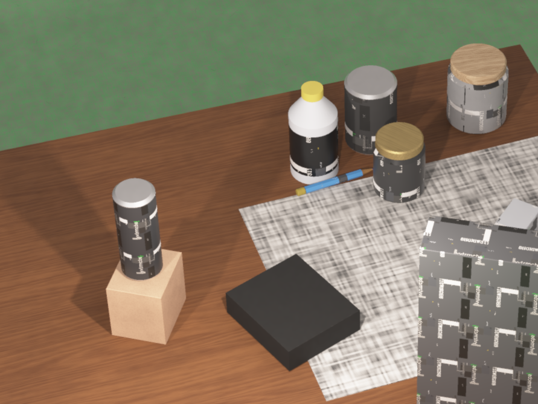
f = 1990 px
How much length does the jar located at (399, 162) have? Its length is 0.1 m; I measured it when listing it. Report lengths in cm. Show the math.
Actual size ≈ 10.0 cm (given)
There's nothing to calculate: the length is 10.0 cm.
